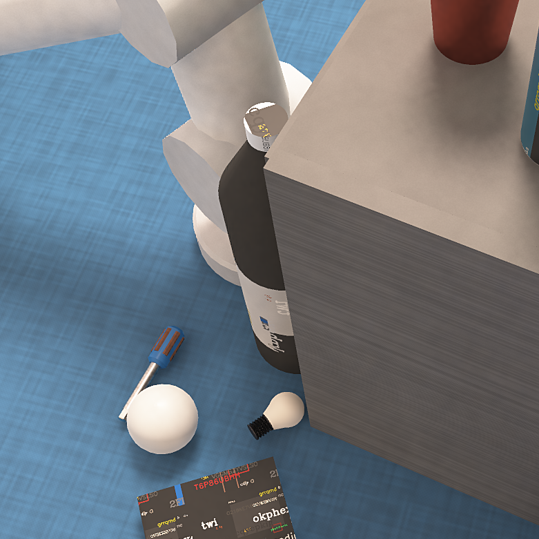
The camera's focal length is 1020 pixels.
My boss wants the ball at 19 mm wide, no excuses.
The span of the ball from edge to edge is 59 mm.
